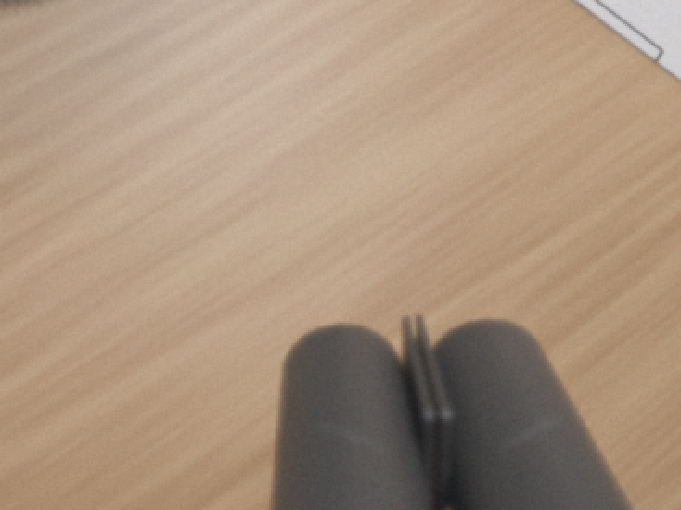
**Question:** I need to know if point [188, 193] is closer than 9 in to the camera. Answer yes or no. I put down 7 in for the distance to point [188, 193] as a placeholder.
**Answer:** yes

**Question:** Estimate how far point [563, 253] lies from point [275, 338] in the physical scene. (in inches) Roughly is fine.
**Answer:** 3 in

